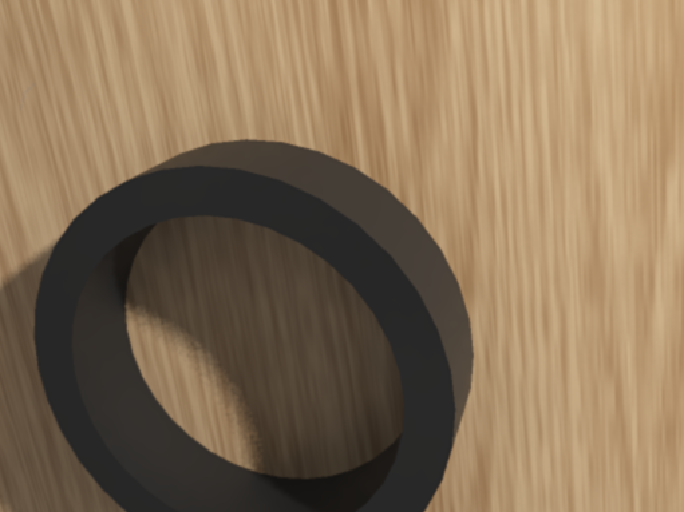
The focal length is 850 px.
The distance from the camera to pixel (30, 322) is 8.6 inches.
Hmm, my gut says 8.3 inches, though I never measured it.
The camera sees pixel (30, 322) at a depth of 8.6 inches.
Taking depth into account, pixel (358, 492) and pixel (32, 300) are 3.8 inches apart.
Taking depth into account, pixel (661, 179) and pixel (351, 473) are 3.8 inches apart.
